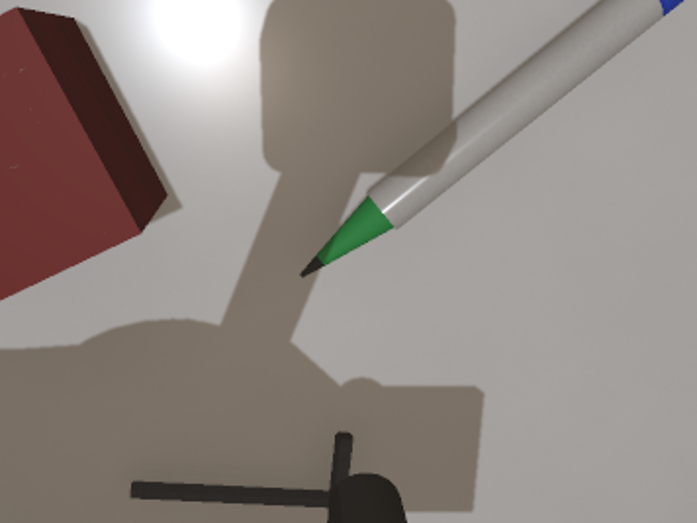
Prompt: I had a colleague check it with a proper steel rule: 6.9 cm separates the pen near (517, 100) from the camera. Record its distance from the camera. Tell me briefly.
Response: The pen near (517, 100) has a depth from the camera of 6.9 cm.

